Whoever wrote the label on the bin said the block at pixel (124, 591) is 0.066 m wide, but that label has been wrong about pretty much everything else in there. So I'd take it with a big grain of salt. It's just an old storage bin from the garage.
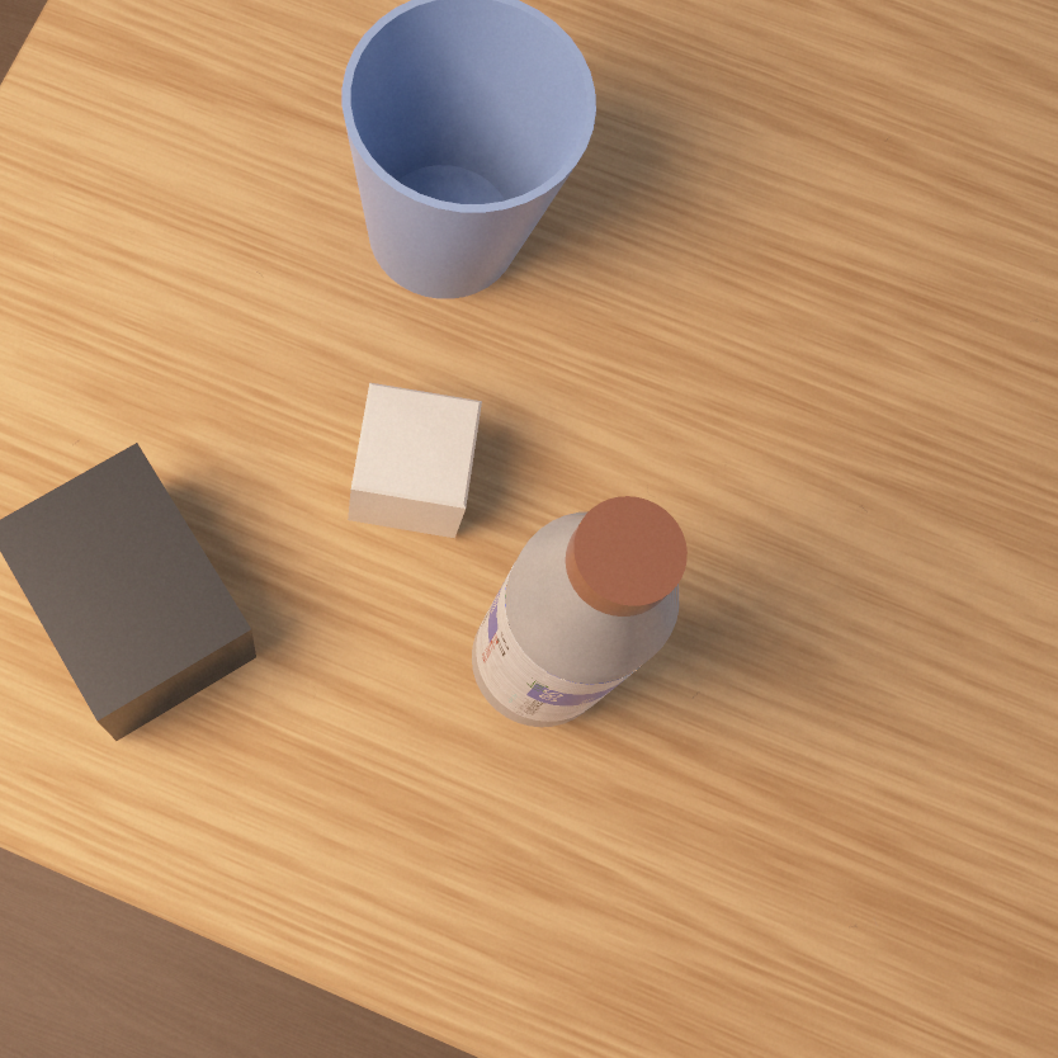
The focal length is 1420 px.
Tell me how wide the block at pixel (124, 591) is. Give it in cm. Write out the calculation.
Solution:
Depth ≈ 47.7 cm
Edges: (48, 635), (201, 548)
Apparent size = √((201 - 48)² + (635 - 548)²) = 176 px
True size = depth × apparent size / focal length = 47.7 × 176 / 1420 = 5.9 cm
